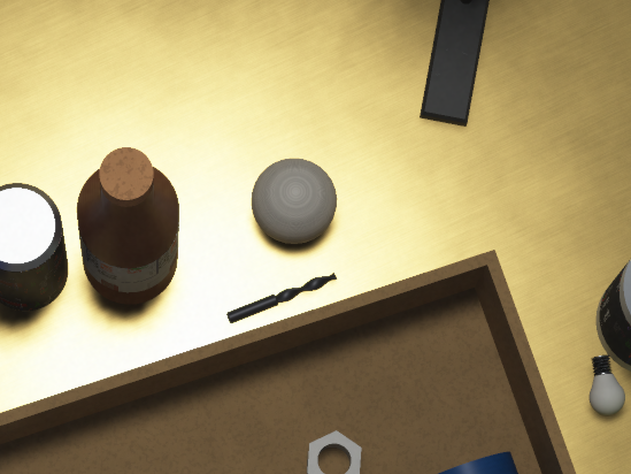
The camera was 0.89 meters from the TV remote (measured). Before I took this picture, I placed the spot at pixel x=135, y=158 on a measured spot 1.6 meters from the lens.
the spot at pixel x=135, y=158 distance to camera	1.6 meters
